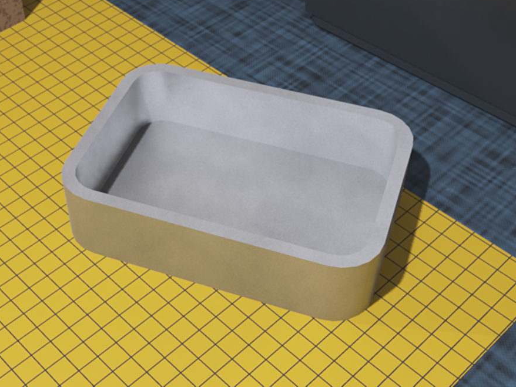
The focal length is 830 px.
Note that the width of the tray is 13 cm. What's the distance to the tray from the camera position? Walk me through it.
Real size ~ 13.0 cm (as stated)
Endpoints: (81, 138), (392, 226)
Apparent size = sqrt((392 - 81)**2 + (226 - 138)**2) = 323 px
Distance = focal length * real size / apparent size = 830 * 13.0 / 323 = 33.4 cm
